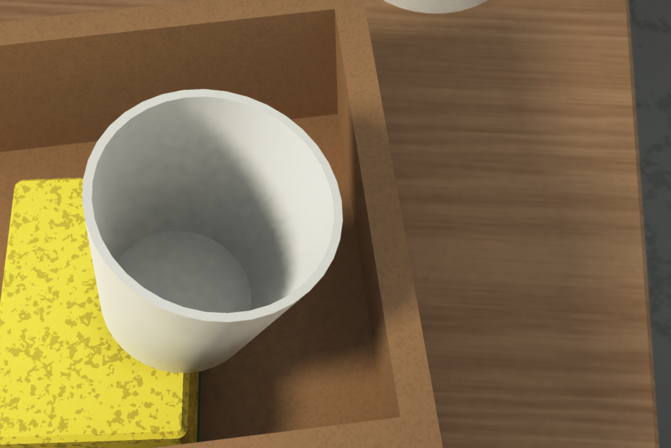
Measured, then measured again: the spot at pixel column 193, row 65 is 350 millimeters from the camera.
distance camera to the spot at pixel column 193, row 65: 350 millimeters
